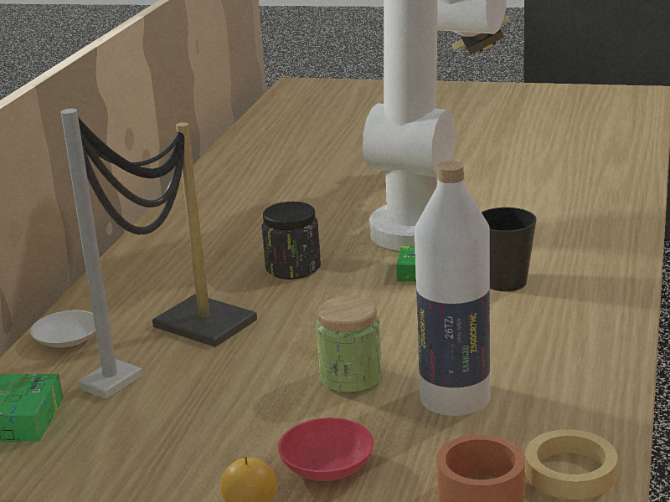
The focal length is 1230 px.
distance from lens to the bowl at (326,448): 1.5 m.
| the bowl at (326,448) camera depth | 1.5 m |
